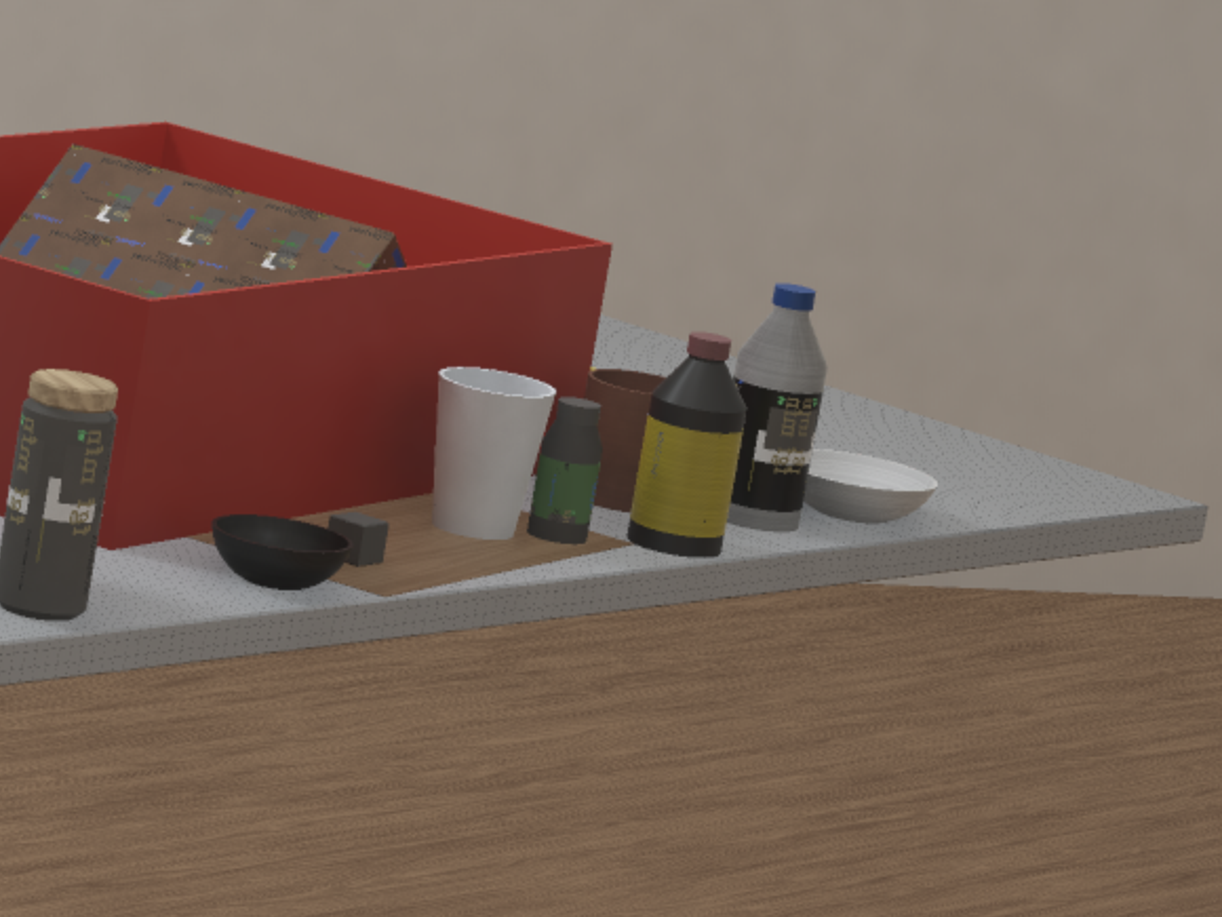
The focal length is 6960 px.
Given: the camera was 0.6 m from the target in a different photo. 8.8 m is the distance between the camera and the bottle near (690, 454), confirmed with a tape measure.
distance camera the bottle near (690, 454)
8.8 m
